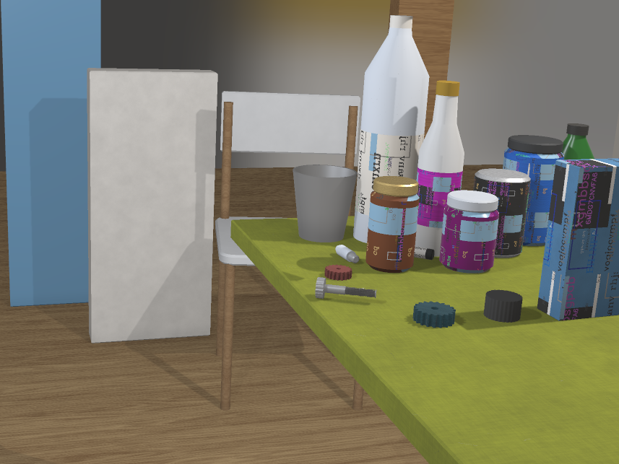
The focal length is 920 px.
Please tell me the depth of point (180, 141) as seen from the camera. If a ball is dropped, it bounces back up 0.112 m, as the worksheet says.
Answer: 2.903 m
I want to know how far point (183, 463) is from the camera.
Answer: 2.295 m
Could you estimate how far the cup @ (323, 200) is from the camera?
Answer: 1.257 m
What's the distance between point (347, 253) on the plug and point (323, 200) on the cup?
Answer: 0.098 m
